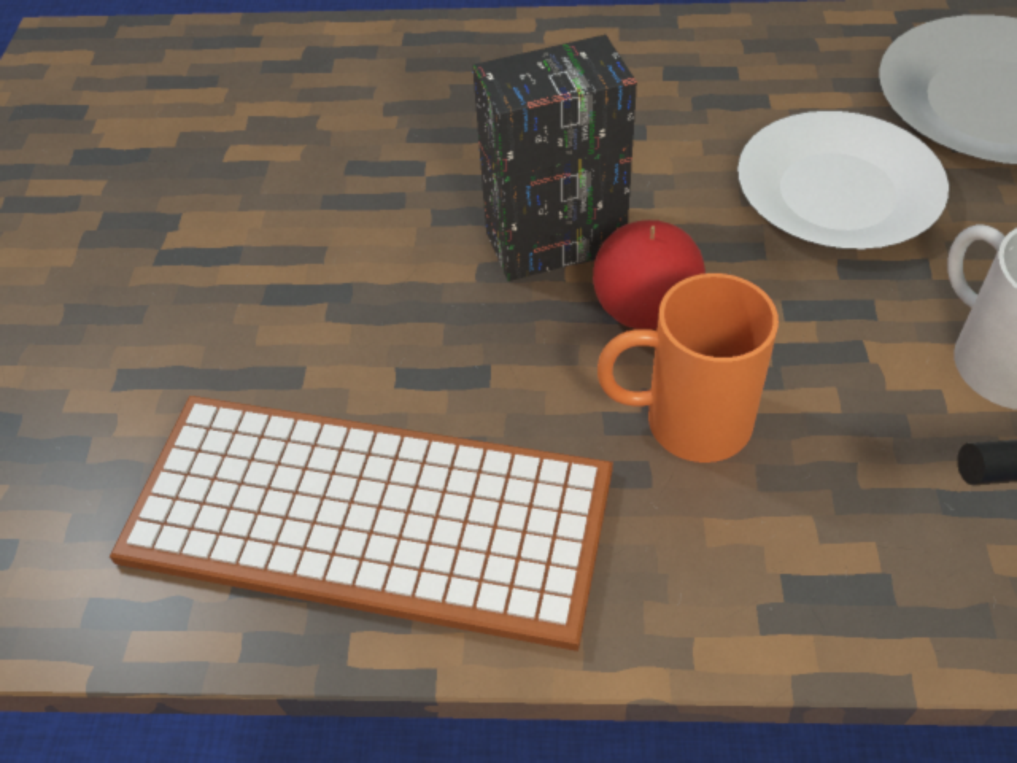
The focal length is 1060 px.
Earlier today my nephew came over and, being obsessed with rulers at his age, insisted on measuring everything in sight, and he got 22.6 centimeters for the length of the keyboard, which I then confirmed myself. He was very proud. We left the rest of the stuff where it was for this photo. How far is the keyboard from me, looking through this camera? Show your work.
Actual size = 22.6 cm, as given
Endpoints: (151, 473), (594, 556)
Apparent size = √((594 - 151)² + (556 - 473)²) = 451 px
Distance = focal length × actual size / apparent size = 1060 × 22.6 / 451 = 53.1 cm
